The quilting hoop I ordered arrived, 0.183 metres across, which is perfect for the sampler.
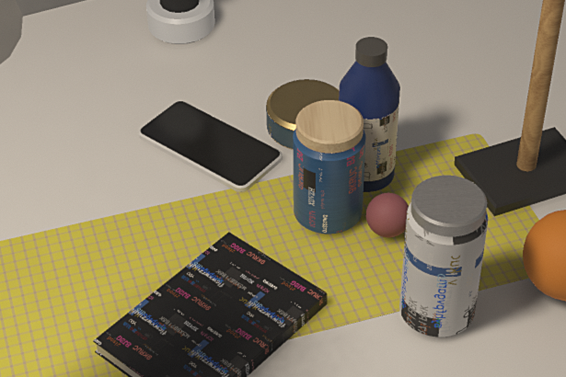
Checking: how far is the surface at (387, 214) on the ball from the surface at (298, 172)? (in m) 0.093
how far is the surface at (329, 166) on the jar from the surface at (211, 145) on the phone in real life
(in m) 0.193
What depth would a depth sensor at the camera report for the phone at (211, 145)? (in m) 1.291
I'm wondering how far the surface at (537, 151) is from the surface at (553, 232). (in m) 0.152
